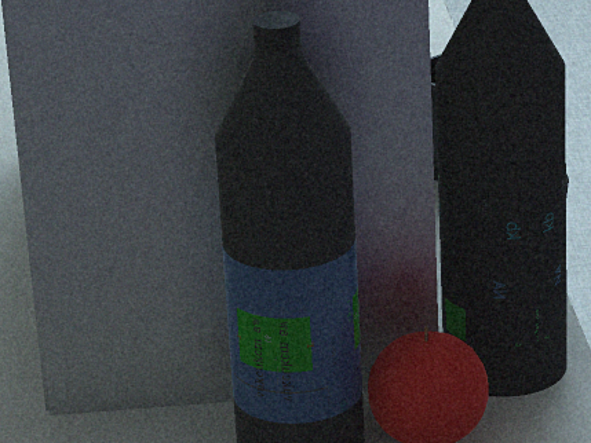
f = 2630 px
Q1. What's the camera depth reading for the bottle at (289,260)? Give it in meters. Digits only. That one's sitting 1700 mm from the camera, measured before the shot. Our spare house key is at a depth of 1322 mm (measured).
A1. 1.7

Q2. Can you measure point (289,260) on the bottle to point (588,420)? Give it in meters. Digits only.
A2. 0.26

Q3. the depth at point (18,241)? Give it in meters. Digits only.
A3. 2.11

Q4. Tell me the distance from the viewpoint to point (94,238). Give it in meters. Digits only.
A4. 1.8

